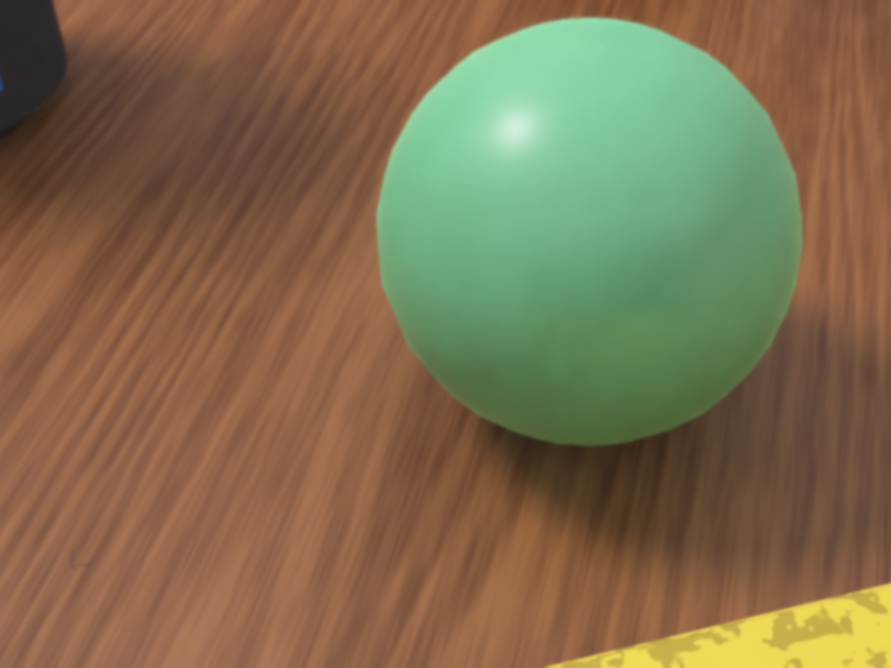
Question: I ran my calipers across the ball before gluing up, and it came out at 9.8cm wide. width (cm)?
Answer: 9.8cm wide.

